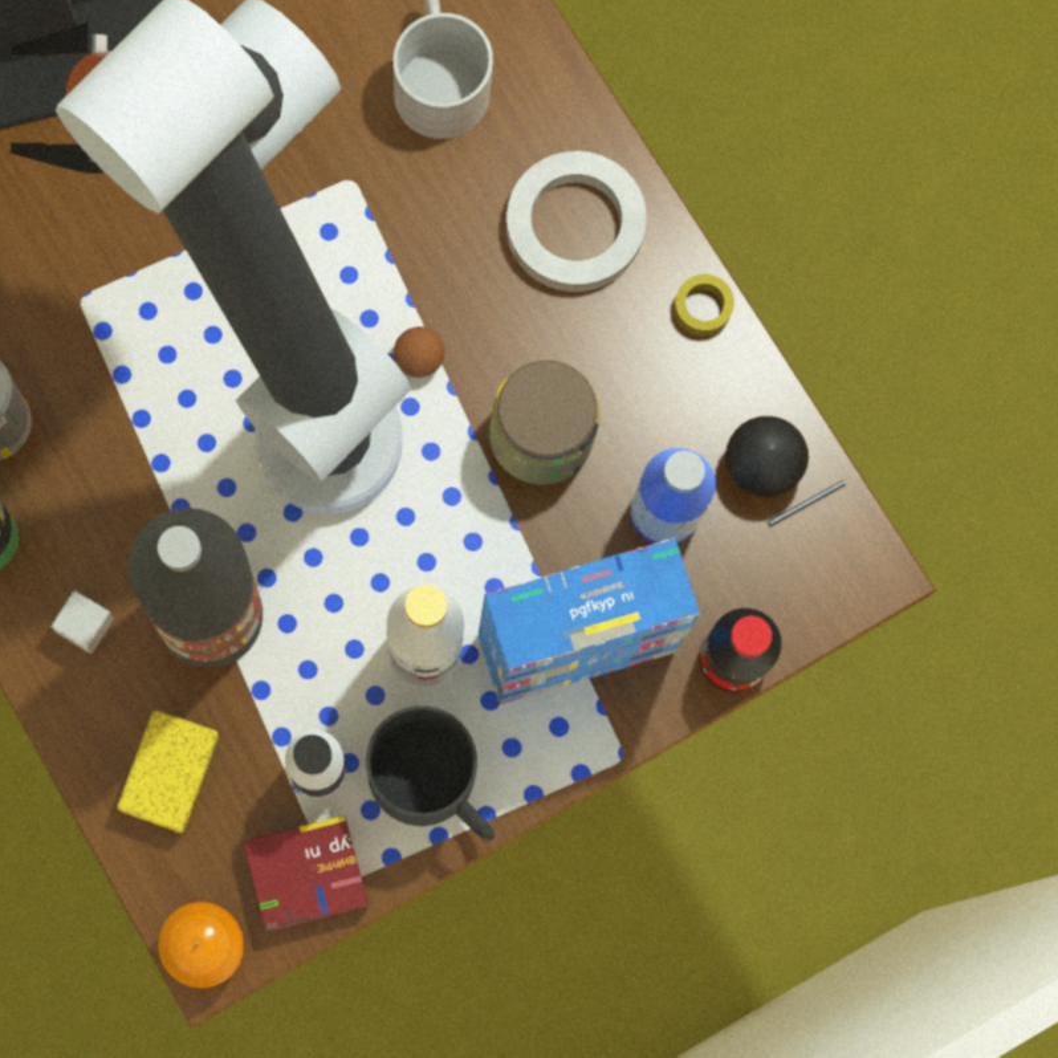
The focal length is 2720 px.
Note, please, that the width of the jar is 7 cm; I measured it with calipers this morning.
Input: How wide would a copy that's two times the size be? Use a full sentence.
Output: That would be 14 cm.
